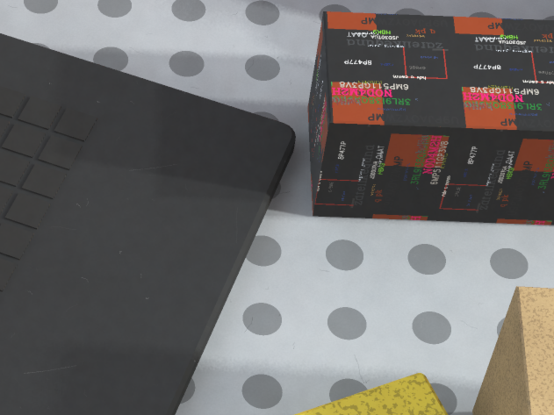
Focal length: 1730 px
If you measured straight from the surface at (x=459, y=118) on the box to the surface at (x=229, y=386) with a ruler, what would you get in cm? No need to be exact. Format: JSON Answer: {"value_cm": 16}
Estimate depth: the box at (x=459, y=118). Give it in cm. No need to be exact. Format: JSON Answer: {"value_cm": 78}
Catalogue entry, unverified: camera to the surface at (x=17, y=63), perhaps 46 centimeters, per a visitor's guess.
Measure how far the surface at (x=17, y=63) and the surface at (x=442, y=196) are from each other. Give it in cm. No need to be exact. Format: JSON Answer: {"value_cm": 22}
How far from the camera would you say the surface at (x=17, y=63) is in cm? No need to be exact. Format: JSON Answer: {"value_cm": 85}
